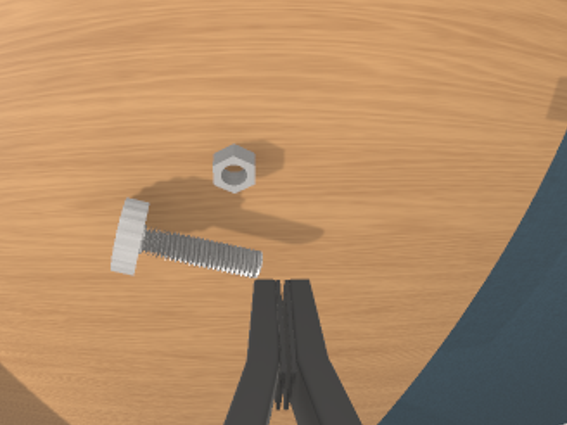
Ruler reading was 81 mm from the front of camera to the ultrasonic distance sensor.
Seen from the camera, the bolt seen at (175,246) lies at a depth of 201 mm.
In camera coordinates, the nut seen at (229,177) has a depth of 197 mm.
